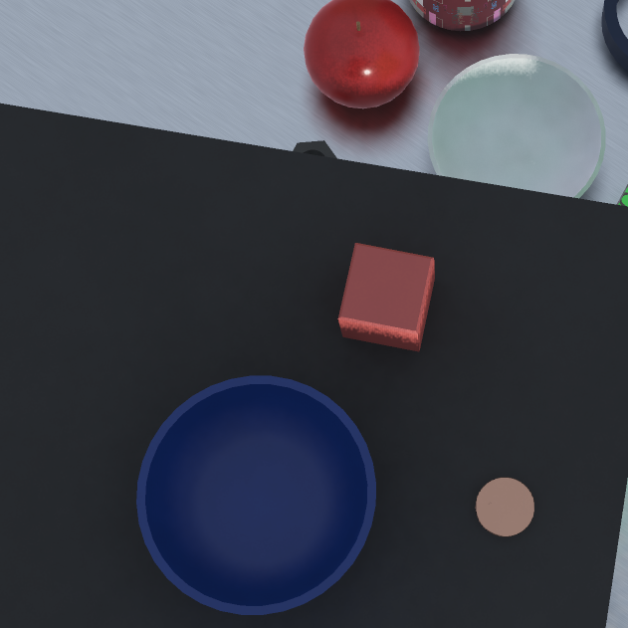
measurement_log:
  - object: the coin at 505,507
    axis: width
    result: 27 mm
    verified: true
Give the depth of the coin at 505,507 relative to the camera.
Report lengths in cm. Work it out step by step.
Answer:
Real size ≈ 2.7 cm (given)
Edges: (476, 507), (533, 507)
Size in pixels = 533 − 476 = 57 px
Focal length ≈ 1790 px
Distance = focal length × real size / size in pixels = 1790 × 2.7 / 57 = 84.8 cm
